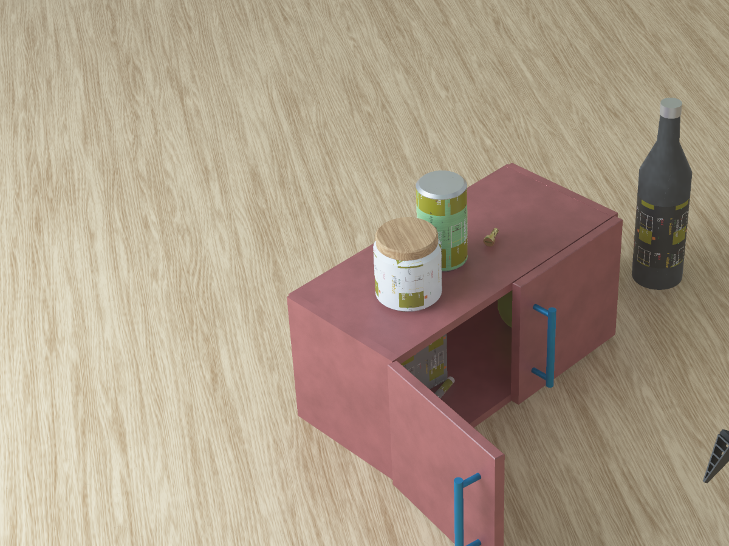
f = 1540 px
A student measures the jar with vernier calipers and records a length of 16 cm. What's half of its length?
8 cm
